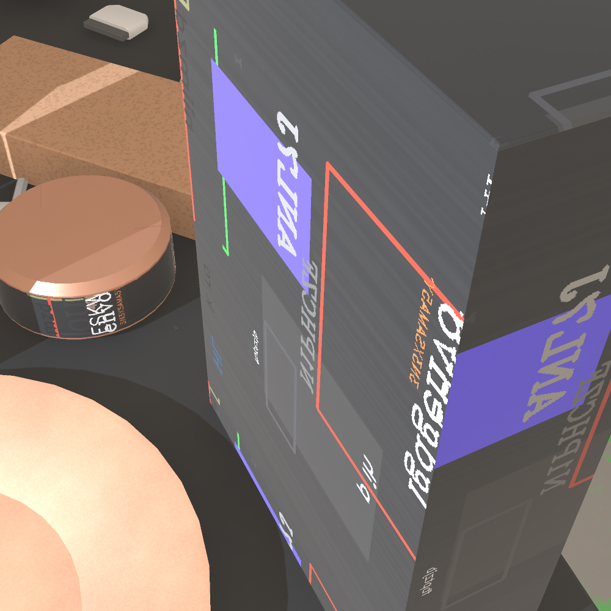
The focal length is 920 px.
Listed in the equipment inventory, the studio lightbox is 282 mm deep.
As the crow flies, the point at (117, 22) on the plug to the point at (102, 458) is 358 mm.
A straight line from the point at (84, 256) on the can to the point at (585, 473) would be 246 mm long.
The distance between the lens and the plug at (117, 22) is 609 mm.
